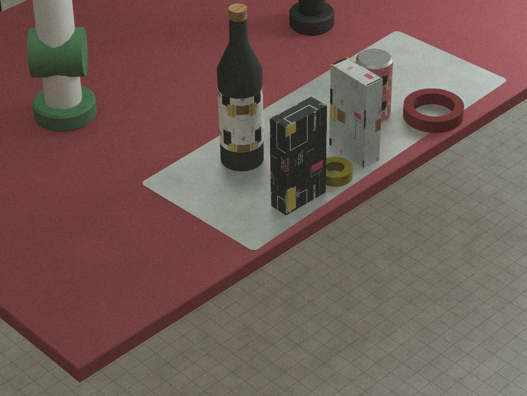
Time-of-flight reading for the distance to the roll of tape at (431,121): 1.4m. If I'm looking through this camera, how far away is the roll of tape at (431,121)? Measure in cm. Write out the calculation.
Distance from the camera = 140.0 cm (given)
No estimate is needed, so the answer is 140.0 cm.
